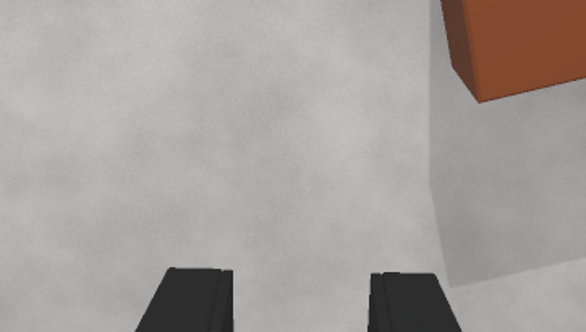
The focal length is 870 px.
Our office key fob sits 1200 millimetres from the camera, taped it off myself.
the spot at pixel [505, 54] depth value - 292 millimetres.
